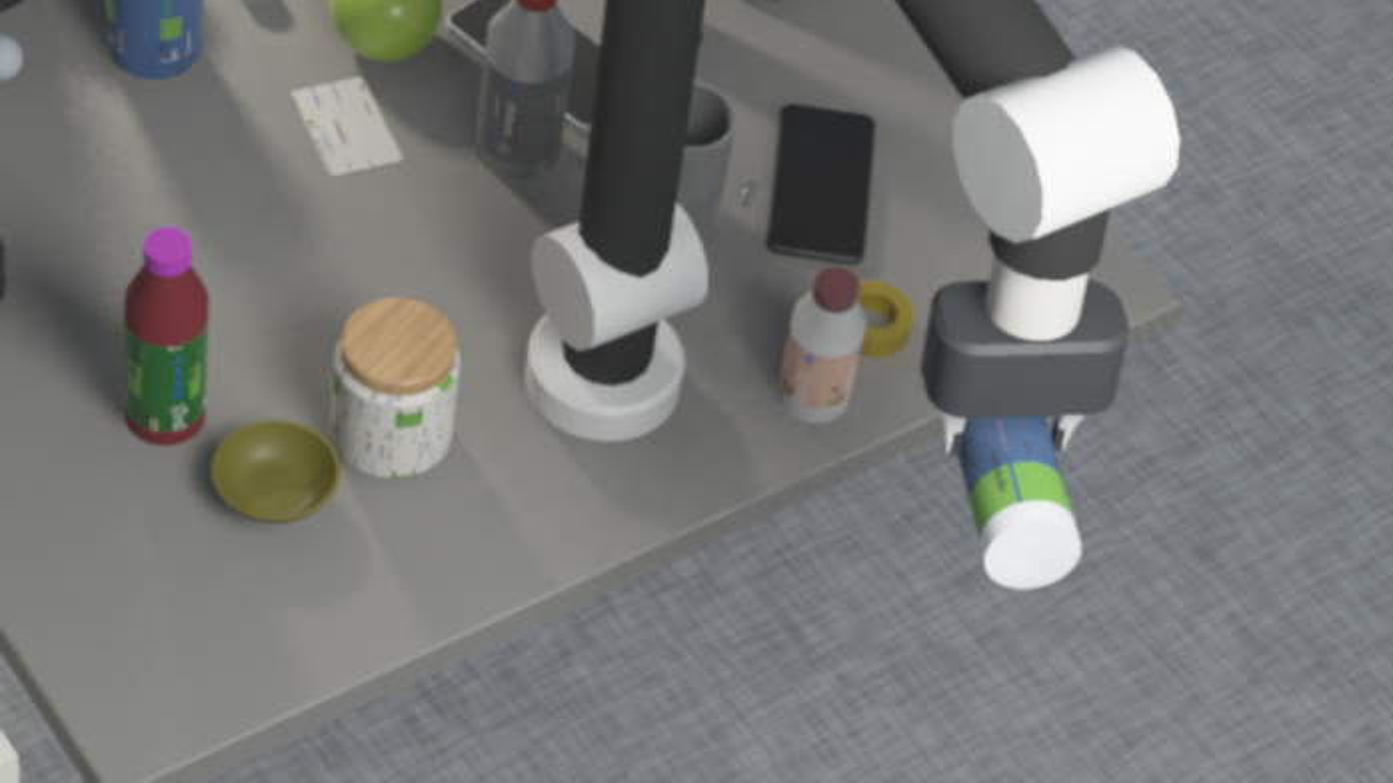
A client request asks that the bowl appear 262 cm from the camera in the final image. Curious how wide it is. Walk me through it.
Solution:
Depth: about 240.9 cm
Edges: (212, 471), (340, 471)
Apparent size = 340 - 212 = 128 px
Focal length: about 3720 px
Actual size = depth * apparent size / focal length = 240.9 * 128 / 3720 = 8.3 cm
